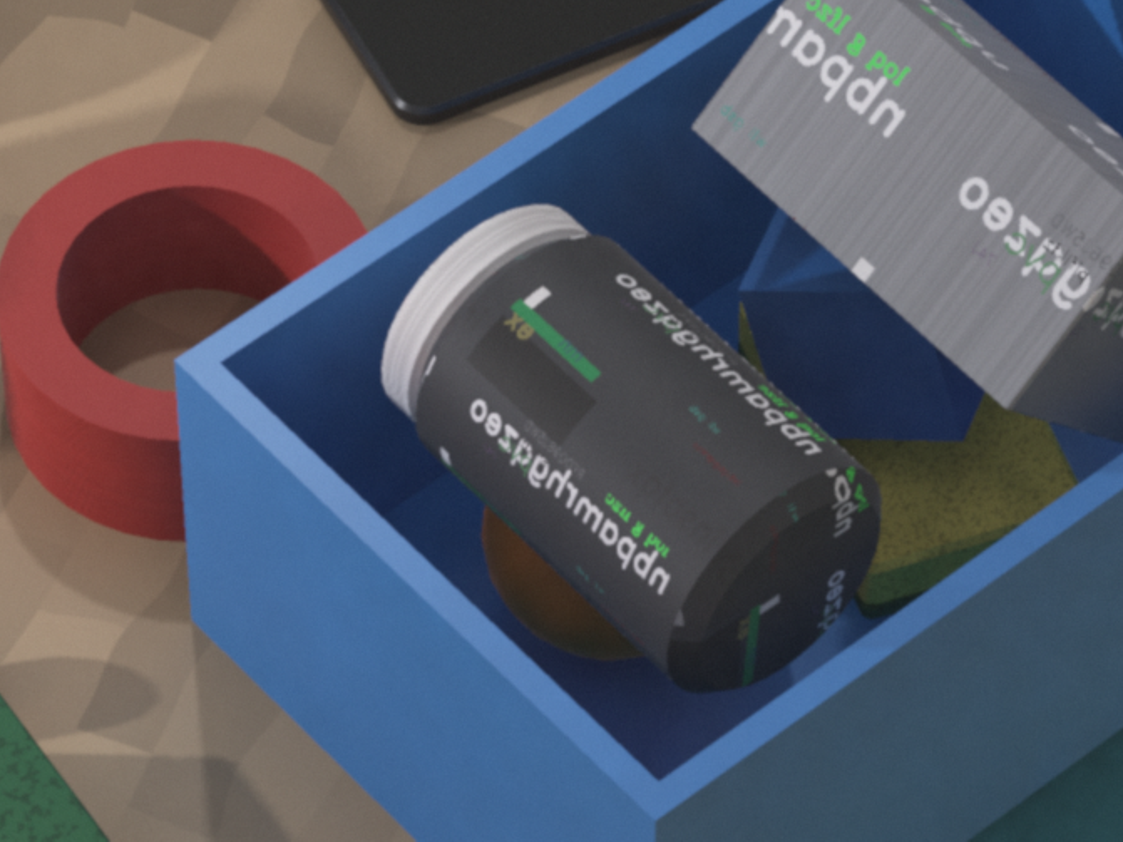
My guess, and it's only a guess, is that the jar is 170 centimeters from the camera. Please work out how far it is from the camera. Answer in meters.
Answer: Roughly 1.95 m.
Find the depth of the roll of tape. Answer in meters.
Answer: Roughly 2.15 m.
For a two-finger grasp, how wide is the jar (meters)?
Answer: Roughly 0.08 m.
